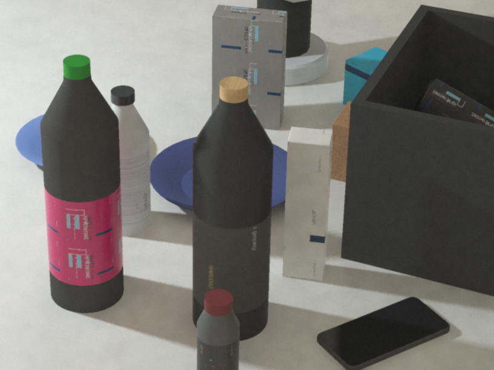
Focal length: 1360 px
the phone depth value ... 1.54 m
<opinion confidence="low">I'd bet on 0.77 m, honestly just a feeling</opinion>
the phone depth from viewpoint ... 1.54 m
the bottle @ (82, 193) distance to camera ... 1.51 m
